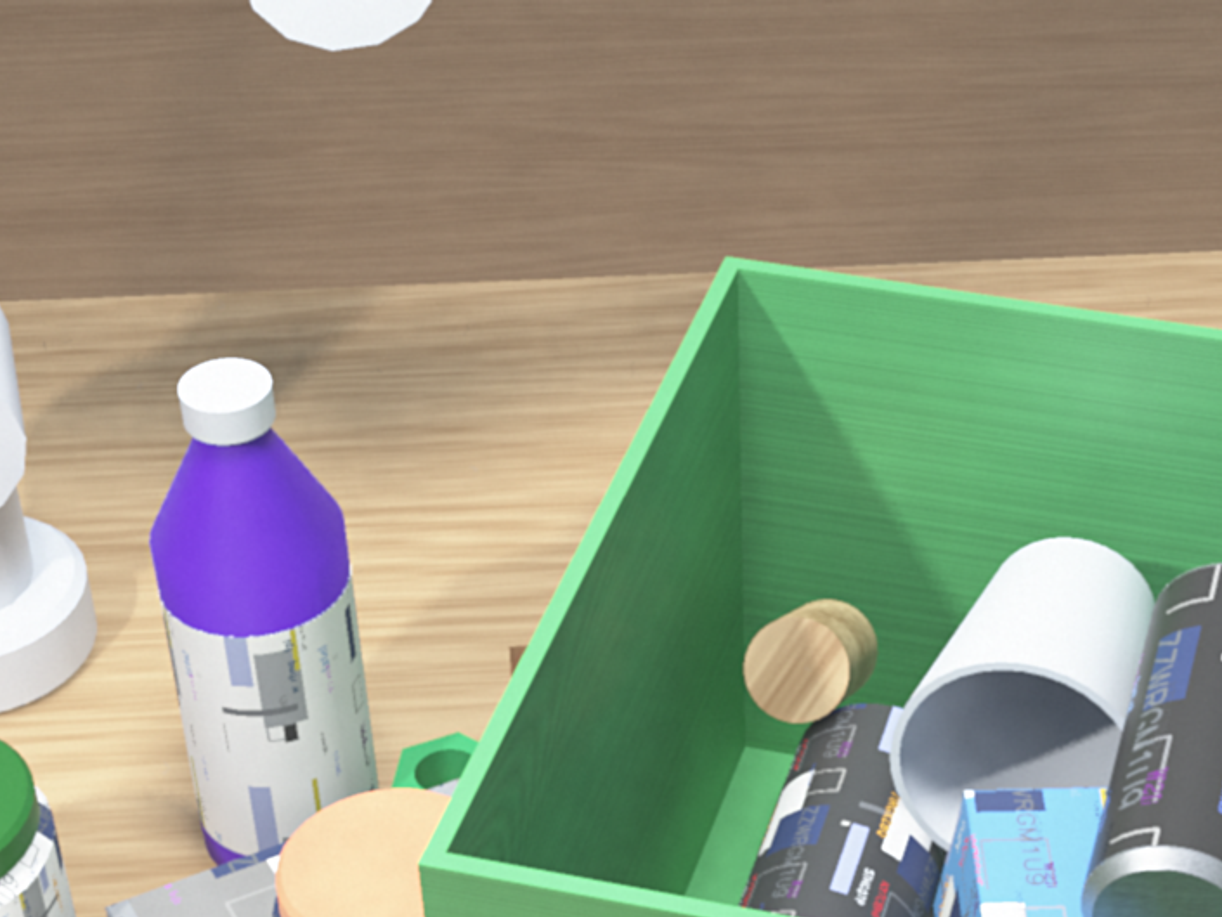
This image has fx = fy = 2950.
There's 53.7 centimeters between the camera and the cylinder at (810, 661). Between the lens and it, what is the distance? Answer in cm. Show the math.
Depth = 53.7 cm (given)
So the depth is 53.7 cm.
